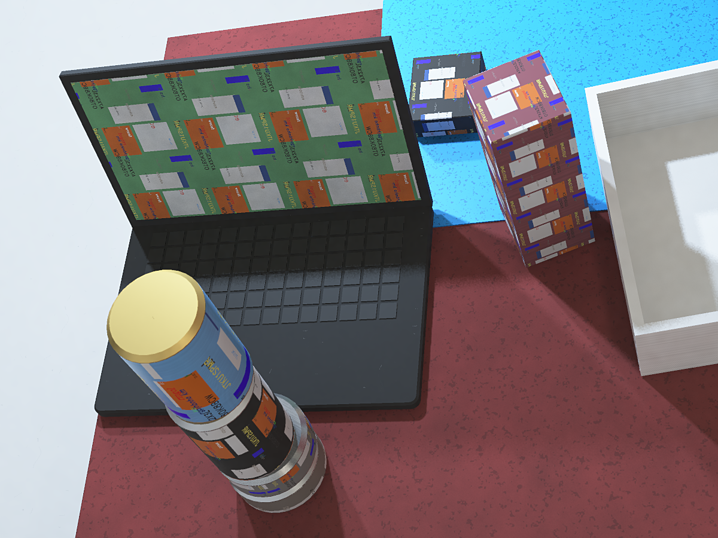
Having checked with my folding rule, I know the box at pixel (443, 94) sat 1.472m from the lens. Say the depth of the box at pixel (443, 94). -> 1.472m
